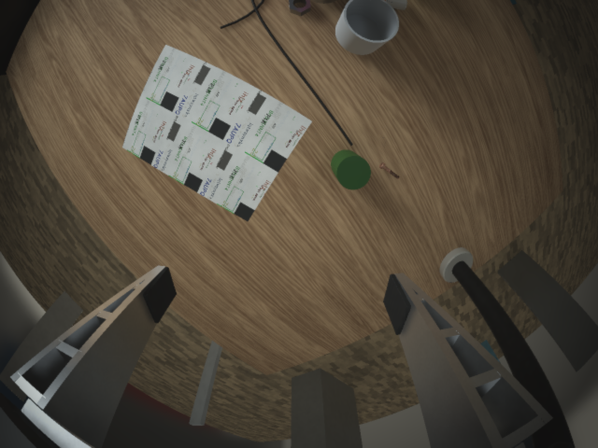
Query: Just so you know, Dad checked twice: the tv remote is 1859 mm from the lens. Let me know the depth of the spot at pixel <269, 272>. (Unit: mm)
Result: 481
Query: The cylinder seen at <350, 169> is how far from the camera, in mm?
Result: 328
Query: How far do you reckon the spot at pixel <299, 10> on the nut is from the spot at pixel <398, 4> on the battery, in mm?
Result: 161
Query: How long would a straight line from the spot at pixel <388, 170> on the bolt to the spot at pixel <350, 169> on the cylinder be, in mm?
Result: 96
